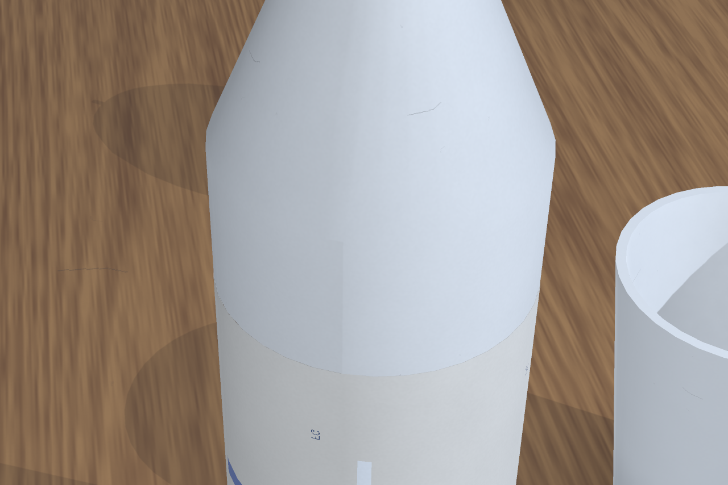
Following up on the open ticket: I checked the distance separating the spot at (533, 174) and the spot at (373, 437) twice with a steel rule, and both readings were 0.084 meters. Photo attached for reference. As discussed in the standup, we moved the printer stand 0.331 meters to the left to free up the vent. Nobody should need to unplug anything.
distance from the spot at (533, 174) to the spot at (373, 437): 0.084 meters.
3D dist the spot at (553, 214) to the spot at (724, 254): 0.186 meters.
